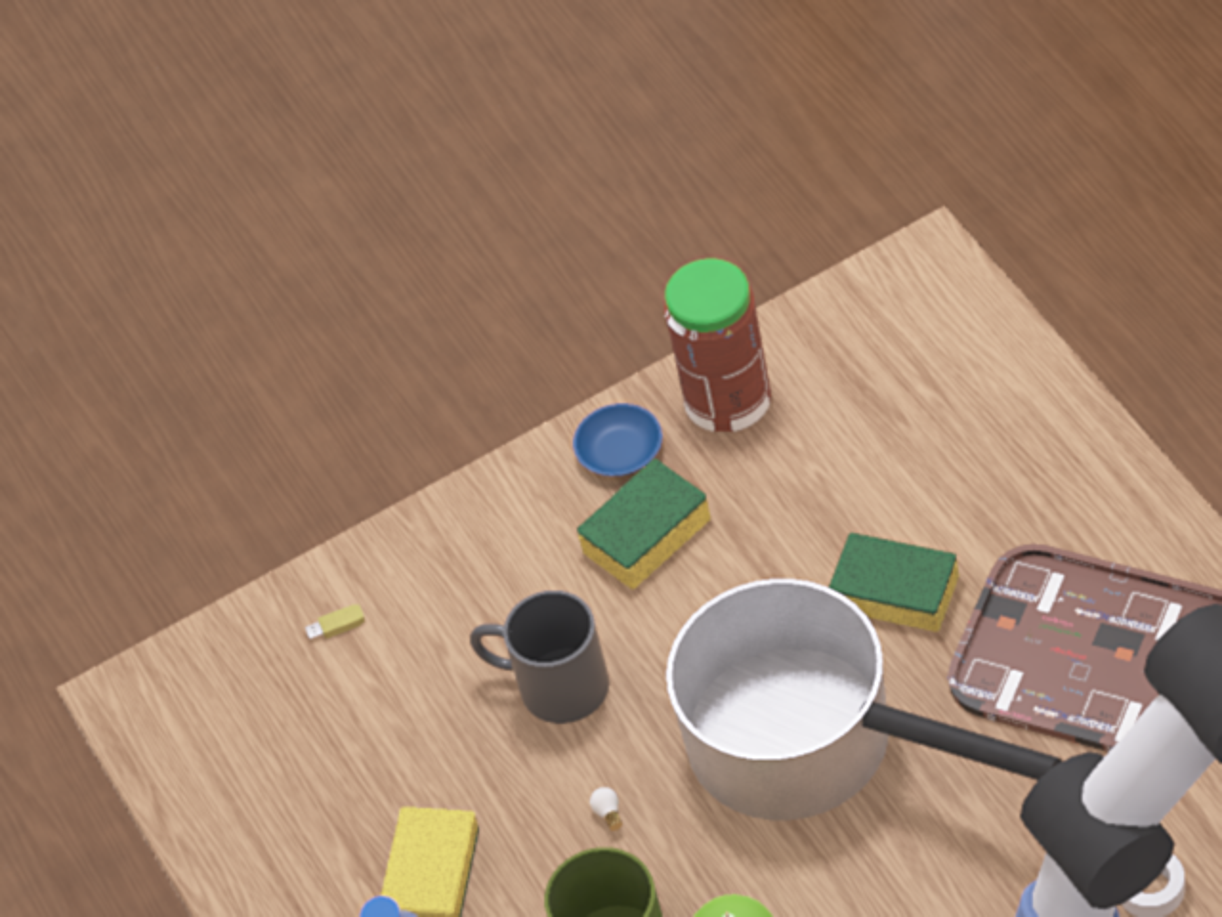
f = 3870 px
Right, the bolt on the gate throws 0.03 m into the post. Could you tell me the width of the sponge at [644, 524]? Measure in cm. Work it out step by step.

Distance ≈ 324.0 cm
Edge pixels: (617, 493), (671, 553)
Size in pixels = √((671 - 617)² + (553 - 493)²) = 81 px
Physical size = distance × size in pixels / focal length = 324.0 × 81 / 3870 = 6.8 cm
